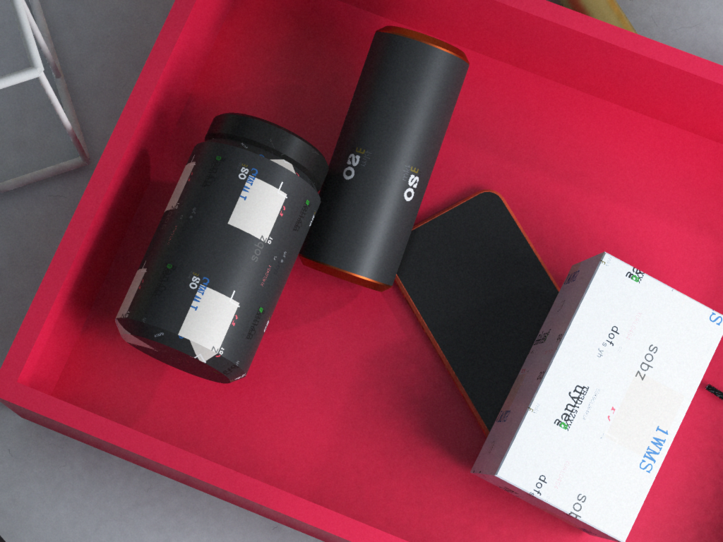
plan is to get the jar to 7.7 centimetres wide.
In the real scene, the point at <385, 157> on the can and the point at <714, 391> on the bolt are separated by 21.9 centimetres, point to point.
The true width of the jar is 7 centimetres.
